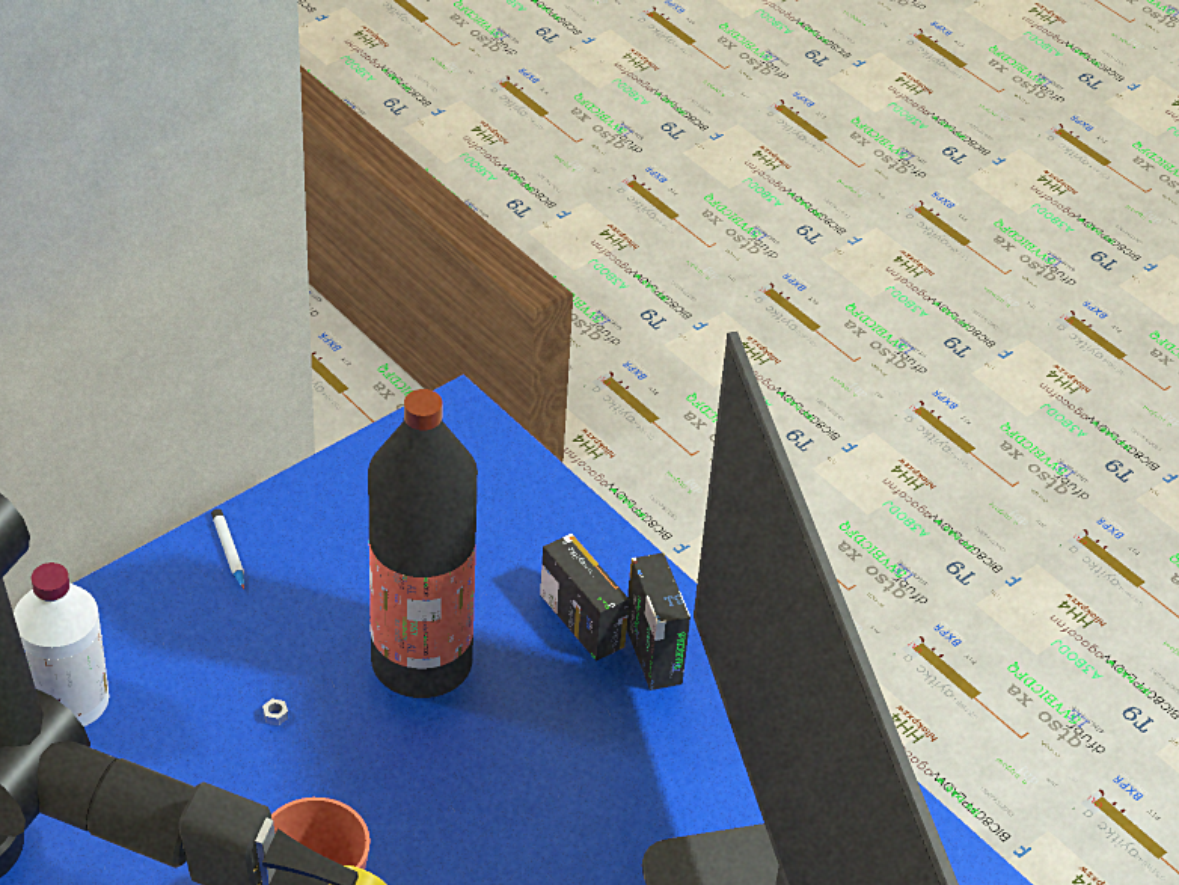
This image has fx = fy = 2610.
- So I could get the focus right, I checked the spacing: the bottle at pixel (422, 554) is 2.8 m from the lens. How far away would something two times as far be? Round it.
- 5.6 m
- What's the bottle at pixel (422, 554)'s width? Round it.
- 0.1 m
